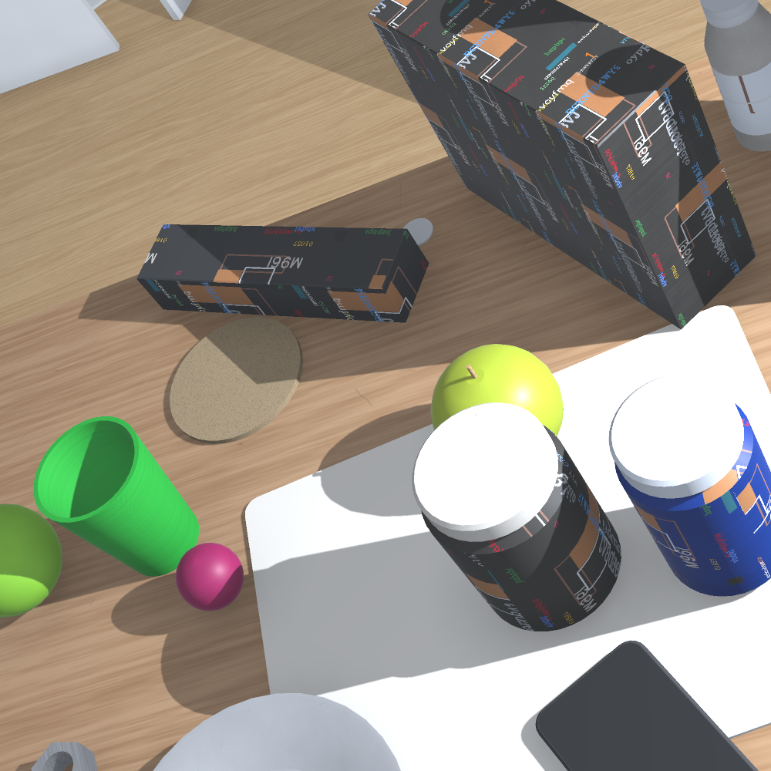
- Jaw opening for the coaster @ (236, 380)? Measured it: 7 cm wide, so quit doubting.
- 7 cm
